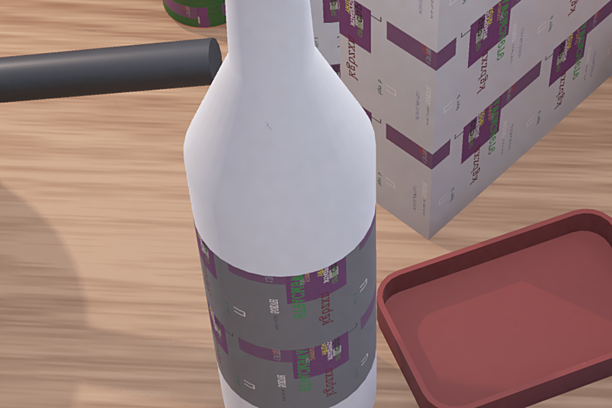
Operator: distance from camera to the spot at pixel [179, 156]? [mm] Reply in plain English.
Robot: About 823mm from the camera.
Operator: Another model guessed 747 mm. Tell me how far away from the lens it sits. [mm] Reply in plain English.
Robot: The depth is 823mm.
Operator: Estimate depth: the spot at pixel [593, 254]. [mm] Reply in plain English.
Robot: It's about 768mm away.
